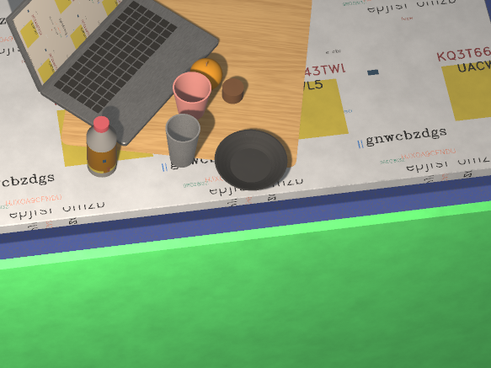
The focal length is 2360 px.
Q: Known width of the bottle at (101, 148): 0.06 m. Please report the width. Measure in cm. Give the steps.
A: Physical span ~ 6.0 cm (as stated)
So the width is 6.0 cm.
